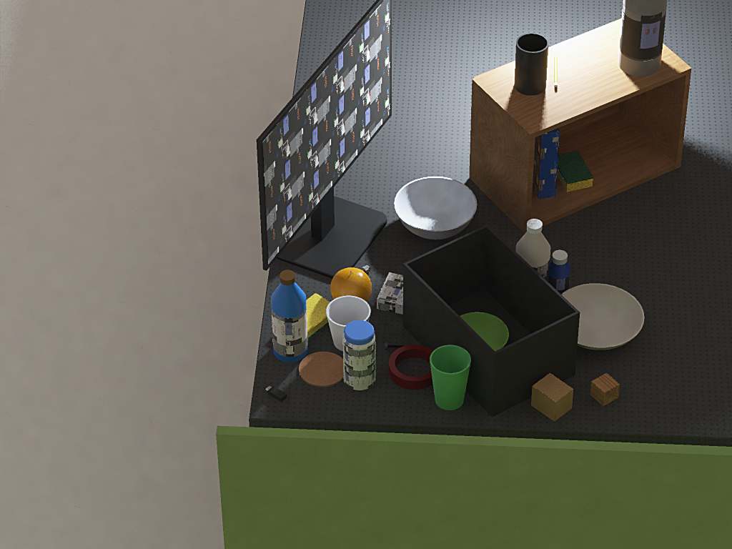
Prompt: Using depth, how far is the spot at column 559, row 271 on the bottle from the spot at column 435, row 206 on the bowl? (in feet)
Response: 1.2

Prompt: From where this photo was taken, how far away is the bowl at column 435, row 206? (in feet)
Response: 16.1

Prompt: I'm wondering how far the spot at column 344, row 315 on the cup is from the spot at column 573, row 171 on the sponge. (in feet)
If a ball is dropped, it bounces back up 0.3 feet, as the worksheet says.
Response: 2.1

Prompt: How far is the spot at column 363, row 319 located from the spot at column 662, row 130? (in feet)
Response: 2.8

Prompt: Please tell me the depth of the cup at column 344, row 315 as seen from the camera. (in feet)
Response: 15.2

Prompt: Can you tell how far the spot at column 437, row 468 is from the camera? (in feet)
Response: 13.3

